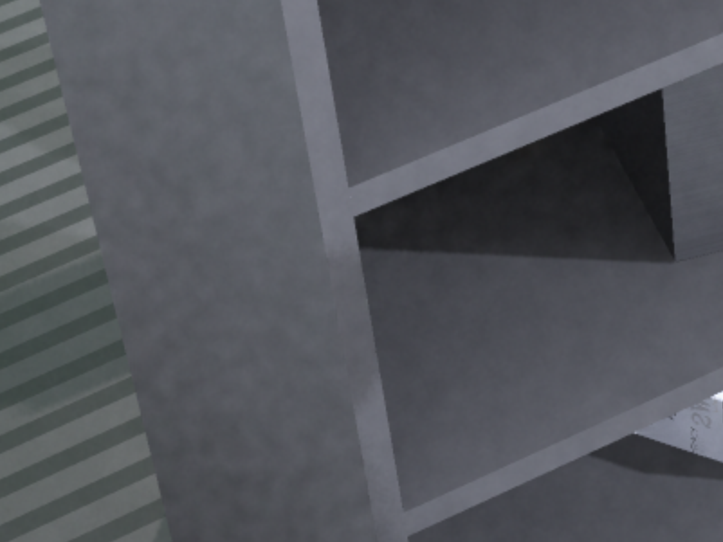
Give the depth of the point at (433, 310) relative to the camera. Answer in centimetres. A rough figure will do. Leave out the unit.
102

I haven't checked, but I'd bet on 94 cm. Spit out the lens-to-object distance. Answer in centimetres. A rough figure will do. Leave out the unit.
102

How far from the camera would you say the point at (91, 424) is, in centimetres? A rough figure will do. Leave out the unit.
147

